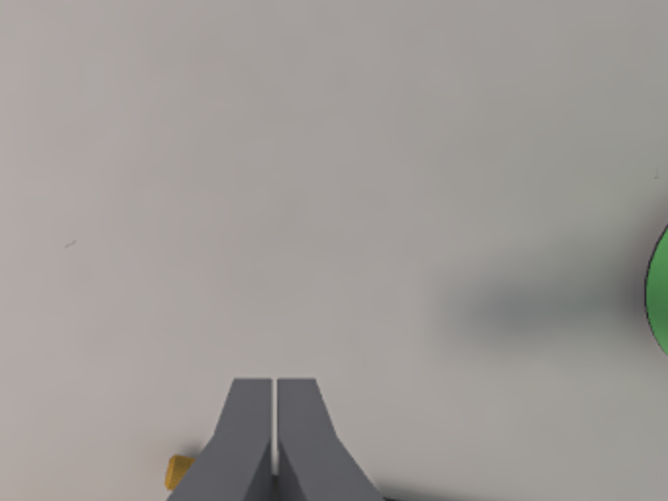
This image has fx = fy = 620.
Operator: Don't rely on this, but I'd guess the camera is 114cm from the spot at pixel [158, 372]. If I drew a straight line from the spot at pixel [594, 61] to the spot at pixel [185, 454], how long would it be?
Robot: 13cm.
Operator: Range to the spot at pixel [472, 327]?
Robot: 16cm.
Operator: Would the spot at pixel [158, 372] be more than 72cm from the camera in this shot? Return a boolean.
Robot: False
